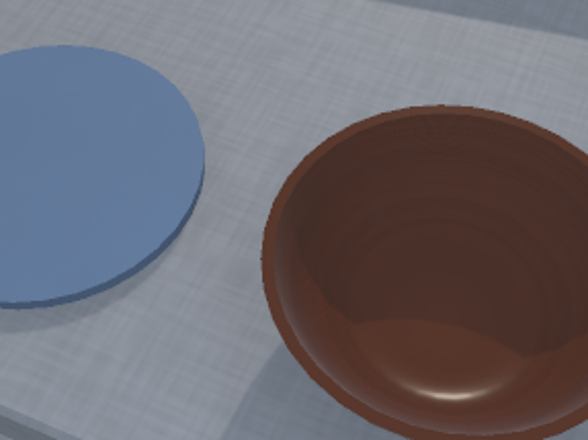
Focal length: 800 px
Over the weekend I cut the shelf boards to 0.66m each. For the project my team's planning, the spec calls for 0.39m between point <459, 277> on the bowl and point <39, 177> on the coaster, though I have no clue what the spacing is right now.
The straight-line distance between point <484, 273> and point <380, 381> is 0.045m.
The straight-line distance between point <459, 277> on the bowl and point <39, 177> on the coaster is 0.123m.
